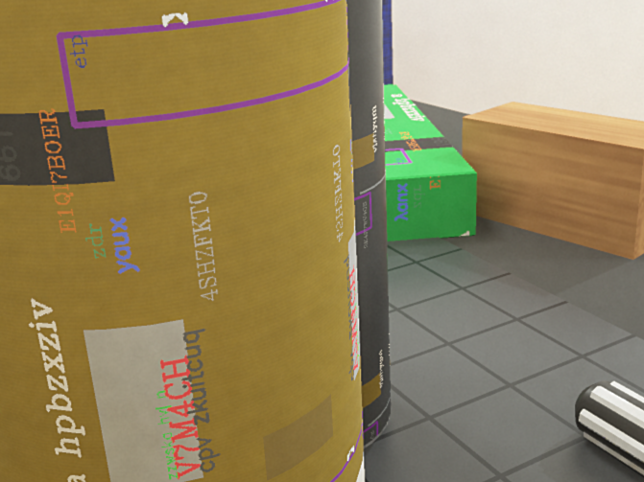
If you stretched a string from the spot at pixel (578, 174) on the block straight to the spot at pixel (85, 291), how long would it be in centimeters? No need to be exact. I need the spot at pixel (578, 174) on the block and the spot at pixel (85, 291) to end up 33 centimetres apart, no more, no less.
28 centimetres
